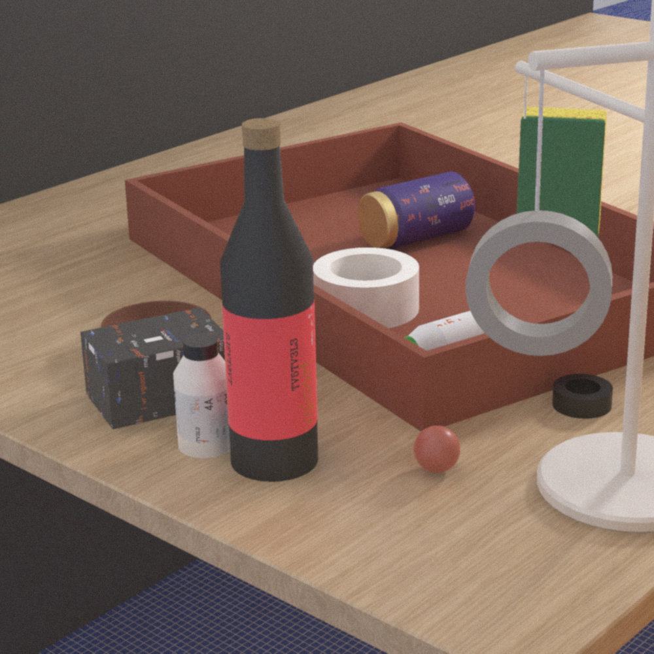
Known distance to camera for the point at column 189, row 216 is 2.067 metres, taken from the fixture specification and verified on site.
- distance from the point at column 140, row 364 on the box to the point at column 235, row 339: 0.193 metres
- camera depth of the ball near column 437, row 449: 1.563 metres
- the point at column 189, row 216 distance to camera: 2.067 metres
